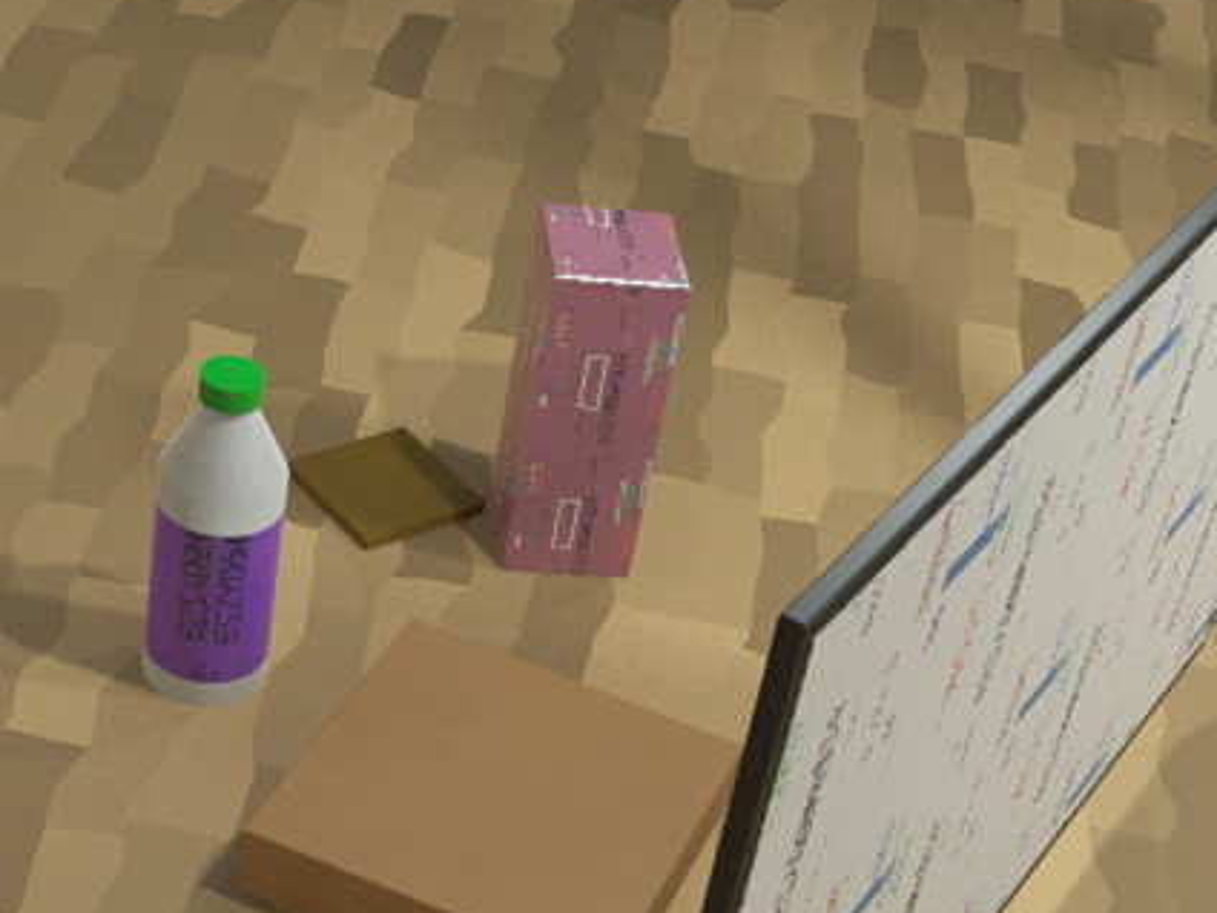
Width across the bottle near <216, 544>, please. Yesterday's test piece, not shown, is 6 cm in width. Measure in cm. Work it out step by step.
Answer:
Depth ≈ 126.2 cm
Endpoints: (152, 525), (278, 536)
Apparent span = √((278 − 152)² + (536 − 525)²) = 126 px
Focal length ≈ 2680 px
Real span = depth × apparent span / focal length = 126.2 × 126 / 2680 = 5.9 cm
